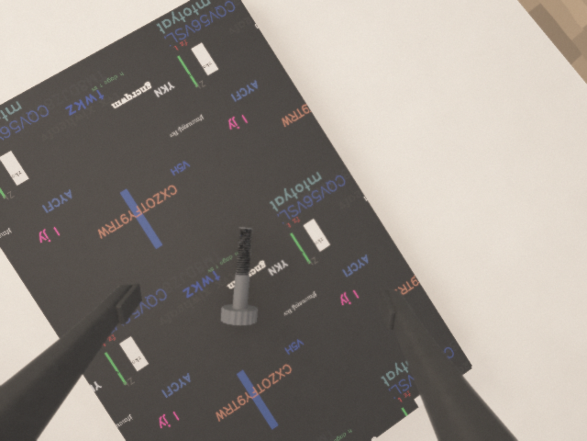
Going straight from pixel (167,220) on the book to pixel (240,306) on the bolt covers 48 mm.
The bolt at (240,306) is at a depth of 133 mm.
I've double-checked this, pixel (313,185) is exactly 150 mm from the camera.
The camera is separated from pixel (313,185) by 150 mm.
